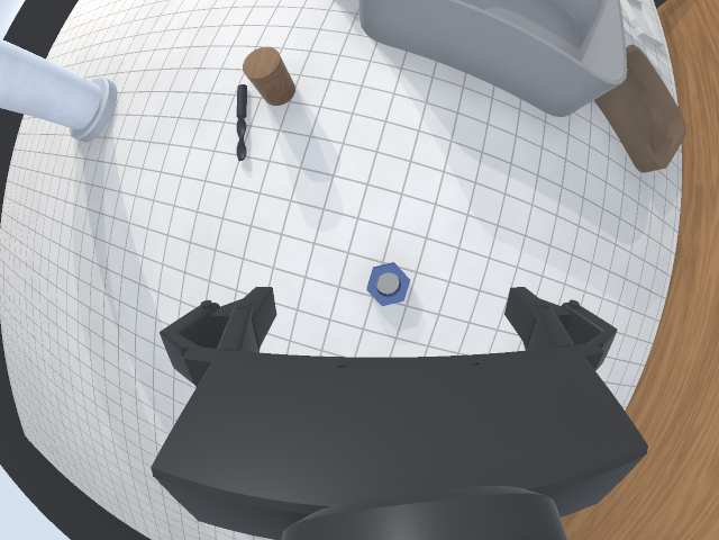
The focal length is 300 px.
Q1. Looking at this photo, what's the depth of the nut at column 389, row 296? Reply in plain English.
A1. Somewhere near 9.9 inches.

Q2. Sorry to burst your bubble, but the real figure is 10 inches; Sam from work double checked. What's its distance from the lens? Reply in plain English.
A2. Depth: 10 inches.

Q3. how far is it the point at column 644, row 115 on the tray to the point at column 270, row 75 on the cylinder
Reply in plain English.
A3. Straight line: 17.6 inches.

